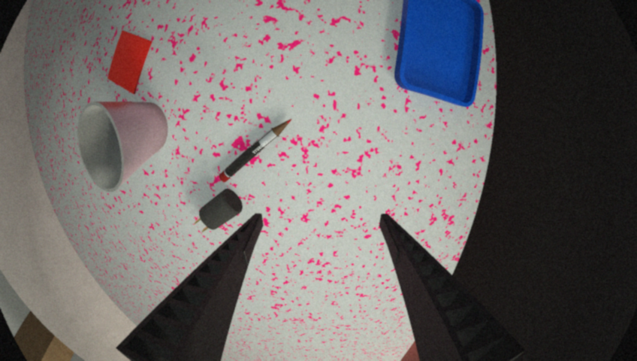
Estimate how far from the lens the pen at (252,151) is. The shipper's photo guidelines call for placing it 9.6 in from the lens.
7.3 in
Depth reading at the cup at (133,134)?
4.9 in
